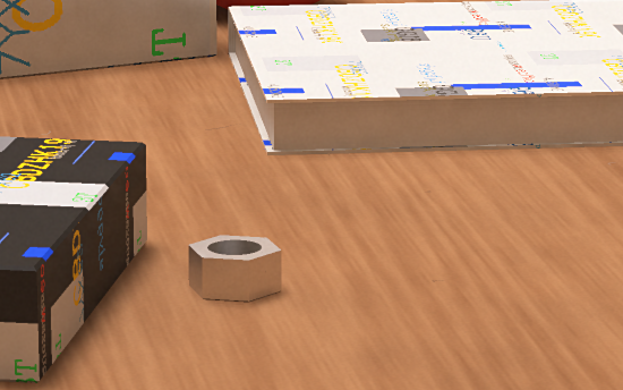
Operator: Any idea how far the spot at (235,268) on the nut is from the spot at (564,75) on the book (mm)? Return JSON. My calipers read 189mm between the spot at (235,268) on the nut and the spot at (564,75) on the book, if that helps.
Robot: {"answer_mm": 189}
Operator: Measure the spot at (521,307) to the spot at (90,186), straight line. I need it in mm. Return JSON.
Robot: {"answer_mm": 103}
